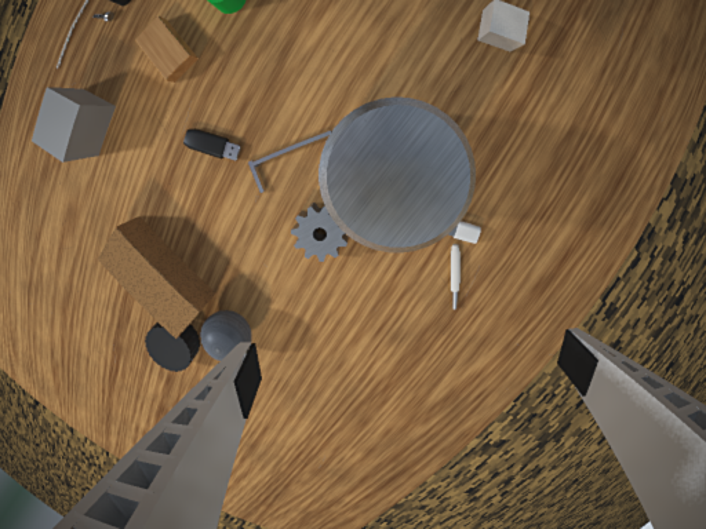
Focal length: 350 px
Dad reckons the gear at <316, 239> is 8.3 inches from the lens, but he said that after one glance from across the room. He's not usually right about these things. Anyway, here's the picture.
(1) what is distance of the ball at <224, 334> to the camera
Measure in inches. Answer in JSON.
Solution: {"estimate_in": 10.5}
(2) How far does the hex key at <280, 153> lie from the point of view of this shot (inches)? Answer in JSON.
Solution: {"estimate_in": 9.9}
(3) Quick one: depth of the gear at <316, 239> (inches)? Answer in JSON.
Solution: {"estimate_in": 10.4}
